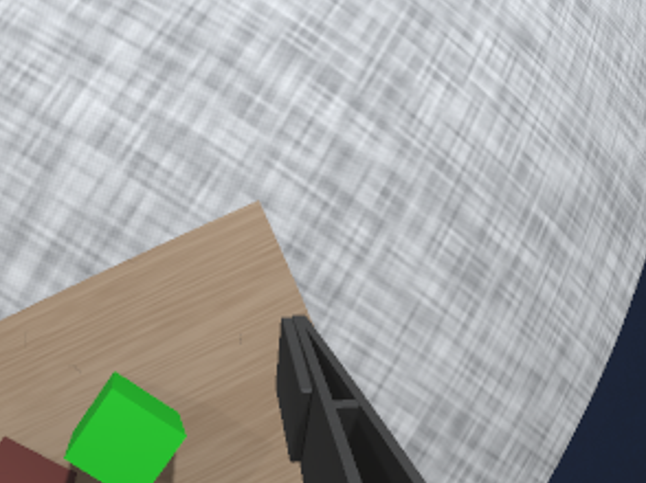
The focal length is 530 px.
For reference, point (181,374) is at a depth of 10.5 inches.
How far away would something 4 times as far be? 42 inches
